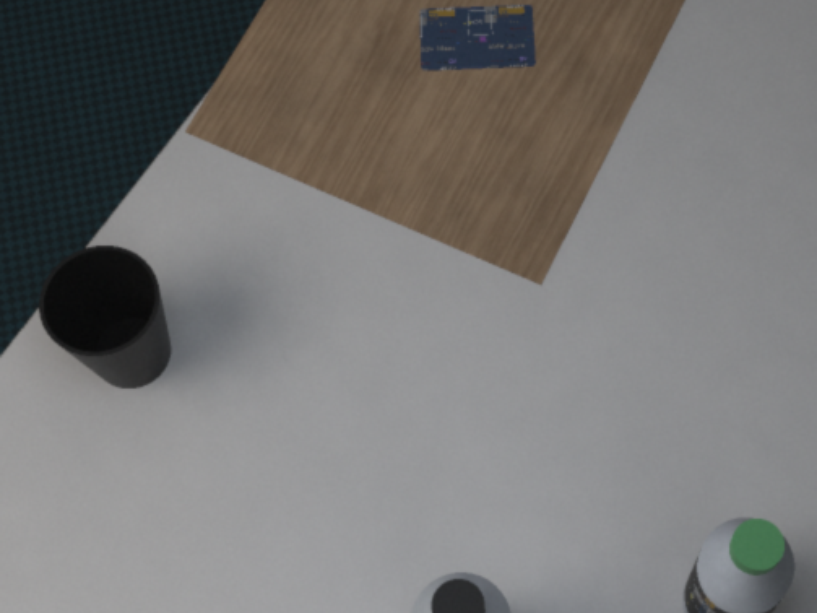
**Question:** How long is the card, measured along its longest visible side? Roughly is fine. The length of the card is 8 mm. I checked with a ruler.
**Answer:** I think there's been a mix-up: it looks like 8 cm, not 8 mm.

